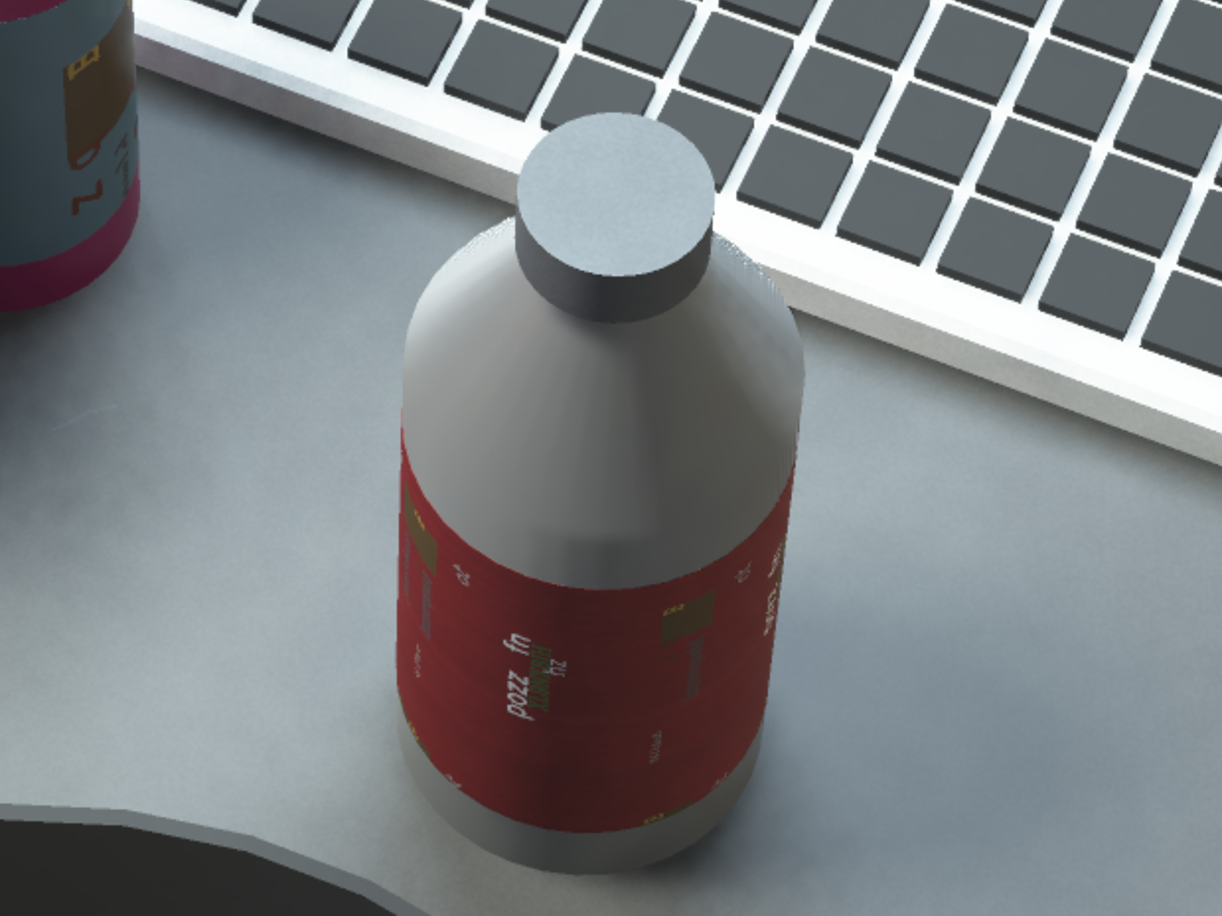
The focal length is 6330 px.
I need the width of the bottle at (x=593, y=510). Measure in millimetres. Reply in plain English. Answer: Measured across, the bottle at (x=593, y=510) comes to 61 millimetres.
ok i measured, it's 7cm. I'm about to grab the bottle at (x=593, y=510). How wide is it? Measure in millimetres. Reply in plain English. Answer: The width across the bottle at (x=593, y=510) works out to 70 millimetres.
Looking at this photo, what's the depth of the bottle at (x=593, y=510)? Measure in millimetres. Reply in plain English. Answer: The bottle at (x=593, y=510) sits 1116 millimetres from the camera.
